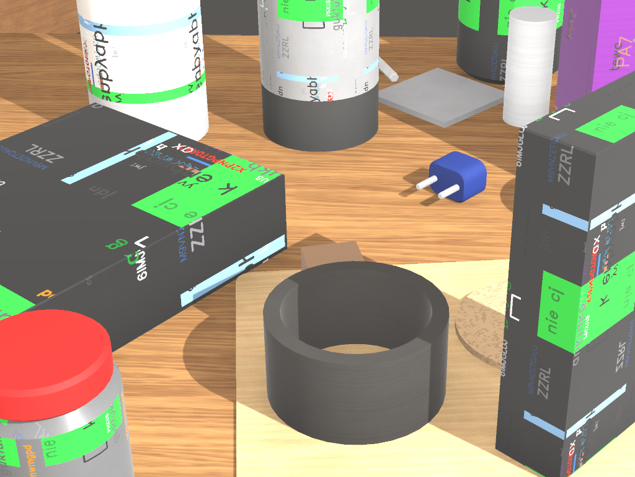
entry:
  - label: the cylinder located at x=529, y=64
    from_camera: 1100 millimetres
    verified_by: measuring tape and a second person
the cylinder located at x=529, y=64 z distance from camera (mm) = 1100
